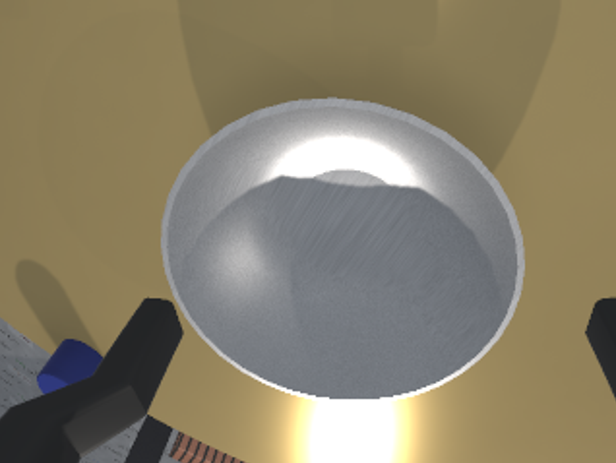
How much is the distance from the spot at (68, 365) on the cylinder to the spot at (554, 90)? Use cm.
36.3 centimeters
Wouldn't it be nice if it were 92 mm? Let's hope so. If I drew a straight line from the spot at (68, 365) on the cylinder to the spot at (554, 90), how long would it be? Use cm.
36.3 centimeters
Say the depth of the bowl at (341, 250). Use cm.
23.8 centimeters
